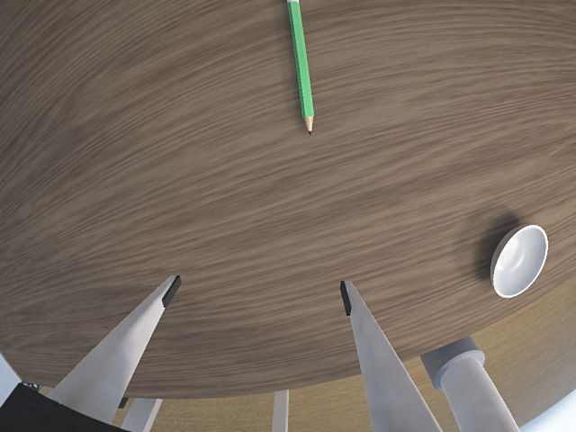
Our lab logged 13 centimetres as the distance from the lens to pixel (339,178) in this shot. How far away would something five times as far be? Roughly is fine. 65 centimetres
